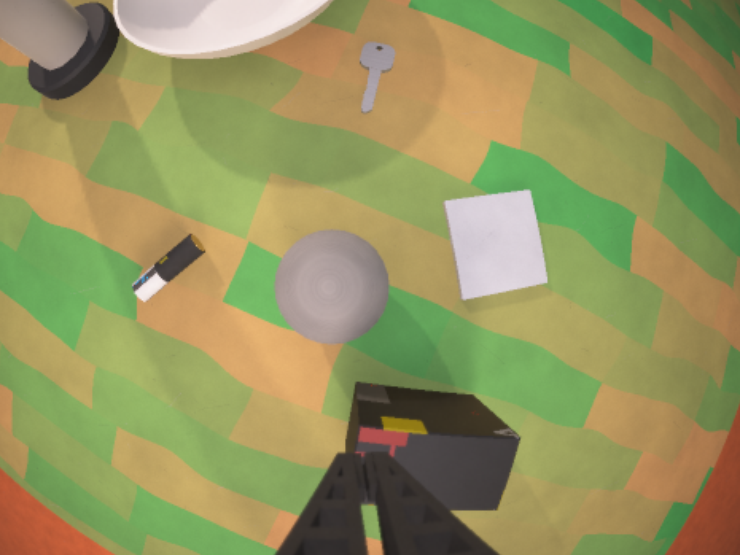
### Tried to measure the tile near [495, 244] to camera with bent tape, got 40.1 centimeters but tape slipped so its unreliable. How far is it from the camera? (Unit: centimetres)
About 21.5 centimetres

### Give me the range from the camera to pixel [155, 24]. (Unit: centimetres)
About 19.1 centimetres

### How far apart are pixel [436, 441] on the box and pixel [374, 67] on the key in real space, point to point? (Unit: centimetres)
About 21.4 centimetres

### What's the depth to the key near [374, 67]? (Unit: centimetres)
About 21.4 centimetres

